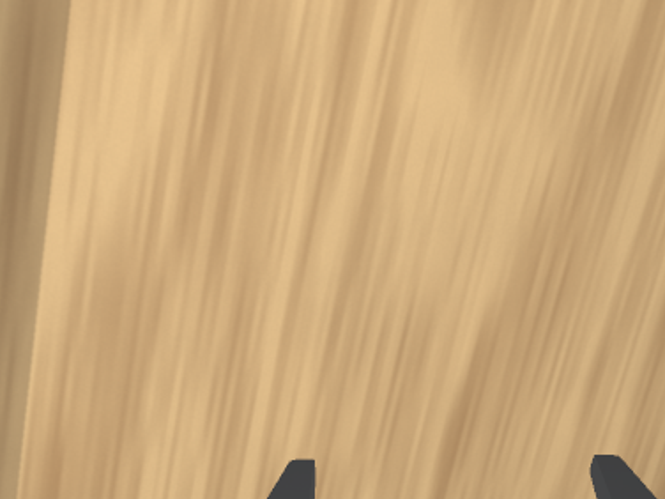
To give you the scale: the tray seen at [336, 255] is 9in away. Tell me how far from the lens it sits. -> 9in
